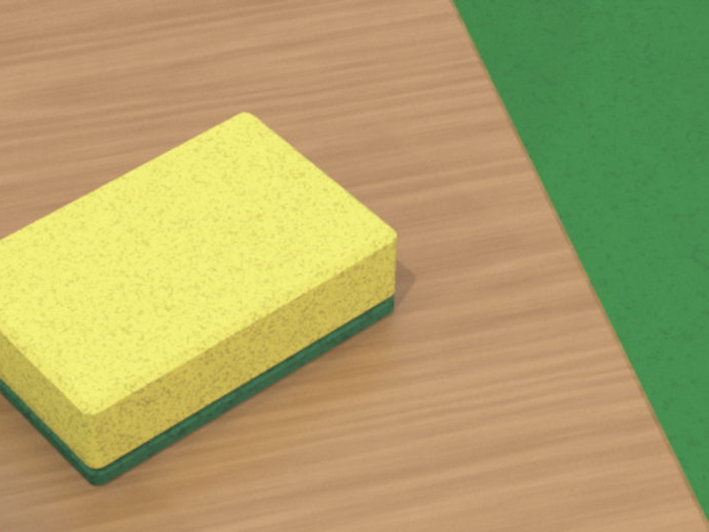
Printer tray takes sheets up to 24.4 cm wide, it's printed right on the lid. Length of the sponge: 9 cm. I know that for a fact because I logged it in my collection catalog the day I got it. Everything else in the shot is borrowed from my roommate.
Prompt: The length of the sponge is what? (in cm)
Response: 9 cm.

